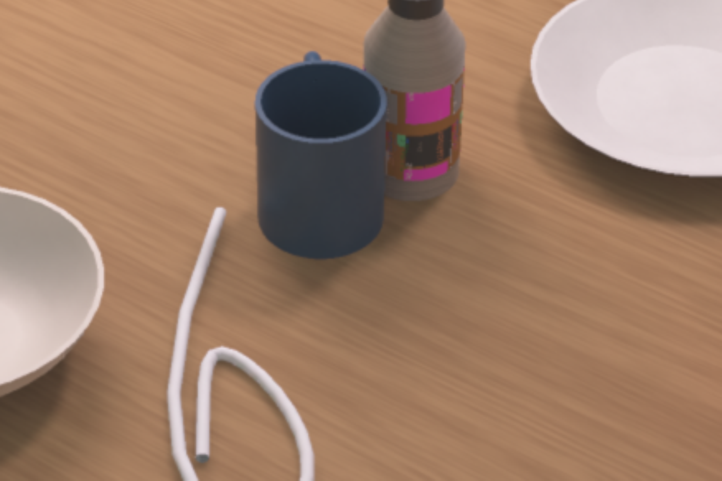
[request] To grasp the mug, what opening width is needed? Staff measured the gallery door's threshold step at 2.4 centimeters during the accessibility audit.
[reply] approximately 6.8 centimeters
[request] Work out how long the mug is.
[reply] approximately 10.8 centimeters
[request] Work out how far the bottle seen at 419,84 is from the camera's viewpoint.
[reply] approximately 122 centimeters
